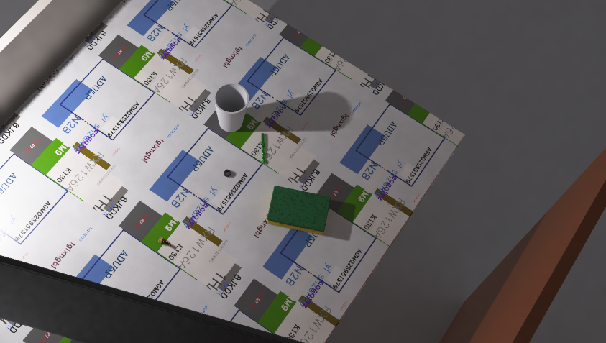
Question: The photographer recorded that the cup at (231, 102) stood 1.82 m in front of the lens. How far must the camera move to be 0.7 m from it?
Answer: 1.12 m

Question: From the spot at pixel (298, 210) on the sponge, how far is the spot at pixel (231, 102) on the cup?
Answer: Roughly 0.27 m

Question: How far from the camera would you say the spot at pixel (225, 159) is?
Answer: Roughly 1.81 m

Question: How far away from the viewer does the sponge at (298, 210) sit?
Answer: Roughly 1.75 m

